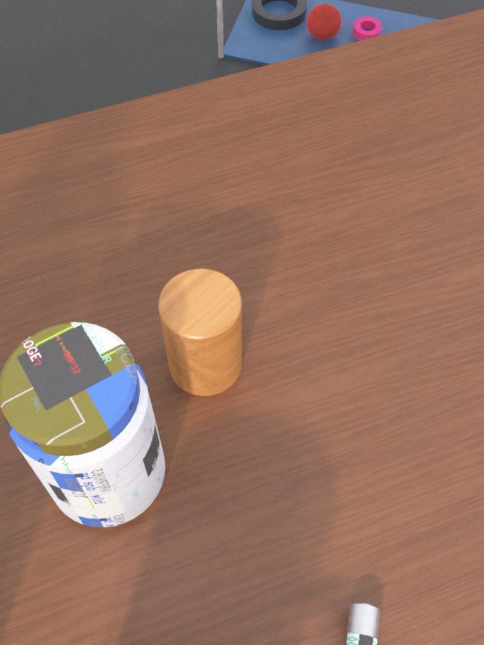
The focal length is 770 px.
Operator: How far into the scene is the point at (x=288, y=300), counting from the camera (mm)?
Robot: 455 mm
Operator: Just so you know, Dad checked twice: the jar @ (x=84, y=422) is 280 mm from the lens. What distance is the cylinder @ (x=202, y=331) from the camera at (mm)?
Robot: 349 mm
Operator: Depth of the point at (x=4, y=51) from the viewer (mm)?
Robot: 1488 mm
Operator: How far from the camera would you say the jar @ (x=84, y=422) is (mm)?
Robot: 280 mm
